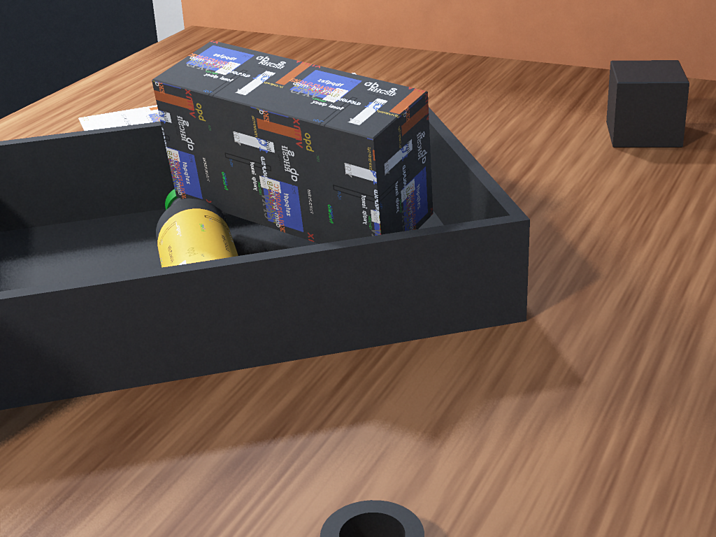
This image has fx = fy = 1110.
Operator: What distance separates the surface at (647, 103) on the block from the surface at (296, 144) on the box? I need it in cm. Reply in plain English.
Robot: Somewhere around 38.4 cm.
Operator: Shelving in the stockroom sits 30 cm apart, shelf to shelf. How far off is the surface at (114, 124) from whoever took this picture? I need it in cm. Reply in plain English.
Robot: Somewhere near 109.4 cm.
